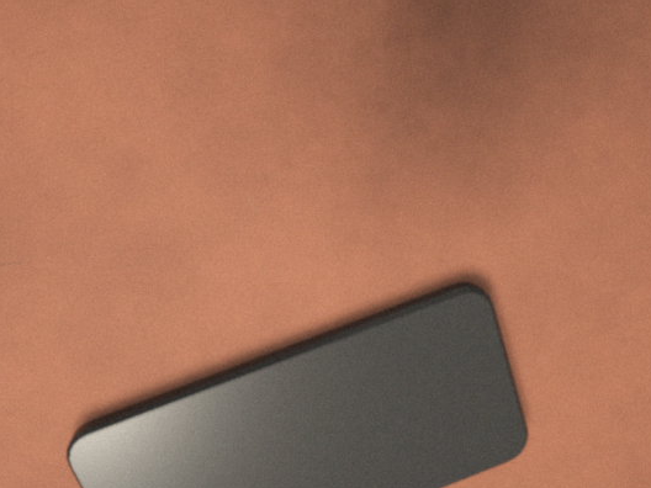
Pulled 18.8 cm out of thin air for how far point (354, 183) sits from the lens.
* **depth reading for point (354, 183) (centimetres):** 21.5
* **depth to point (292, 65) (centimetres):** 20.2
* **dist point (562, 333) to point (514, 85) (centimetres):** 9.7
